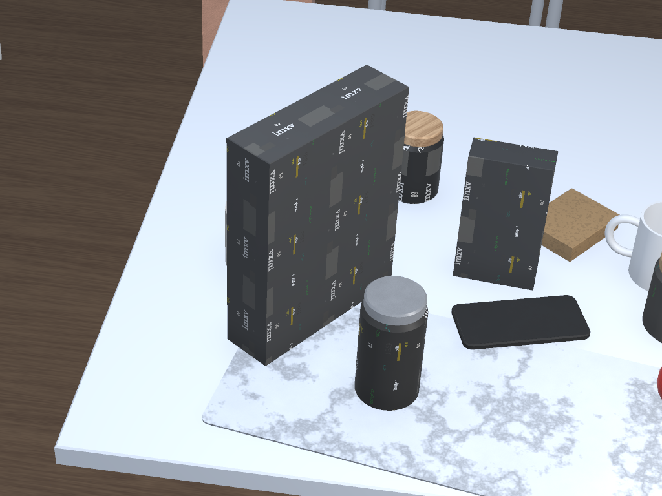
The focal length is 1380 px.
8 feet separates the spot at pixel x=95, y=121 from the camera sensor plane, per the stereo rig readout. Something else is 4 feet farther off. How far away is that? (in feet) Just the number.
12

